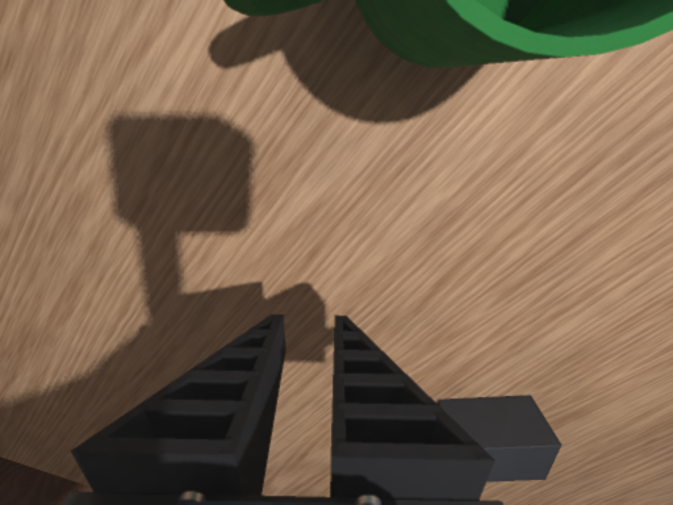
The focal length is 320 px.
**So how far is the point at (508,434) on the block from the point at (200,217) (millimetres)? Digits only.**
225

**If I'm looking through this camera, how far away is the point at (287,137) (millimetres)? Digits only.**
142

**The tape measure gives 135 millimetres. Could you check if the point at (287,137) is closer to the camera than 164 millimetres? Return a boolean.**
true

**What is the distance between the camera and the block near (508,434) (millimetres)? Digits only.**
192

